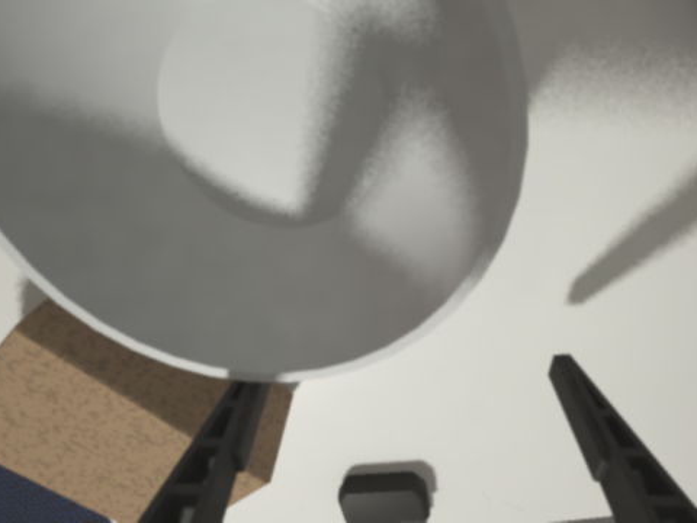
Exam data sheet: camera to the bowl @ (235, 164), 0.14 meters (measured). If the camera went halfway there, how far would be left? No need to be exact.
0.07 meters
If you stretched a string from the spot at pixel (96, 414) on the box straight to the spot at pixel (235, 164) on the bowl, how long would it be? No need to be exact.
0.09 meters
